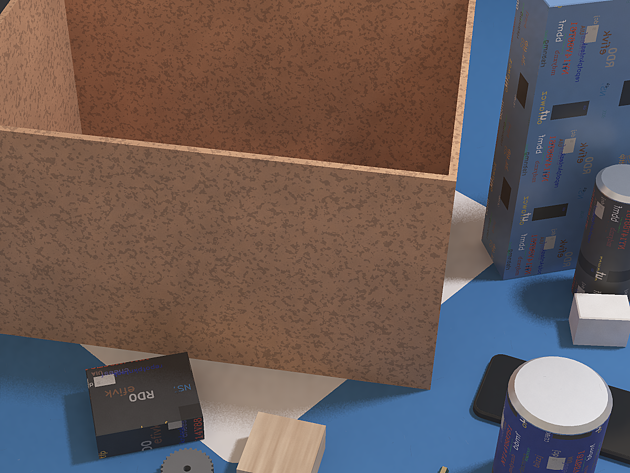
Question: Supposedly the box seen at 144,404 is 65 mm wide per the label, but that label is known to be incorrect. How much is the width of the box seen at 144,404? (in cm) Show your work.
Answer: Distance ≈ 91.6 cm
Endpoints: (92, 414), (197, 395)
Span in pixels = √((197 - 92)² + (414 - 395)²) = 107 px
Focal length ≈ 1160 px
Physical span = distance · span in pixels / focal length = 91.6 · 107 / 1160 = 8.4 cm
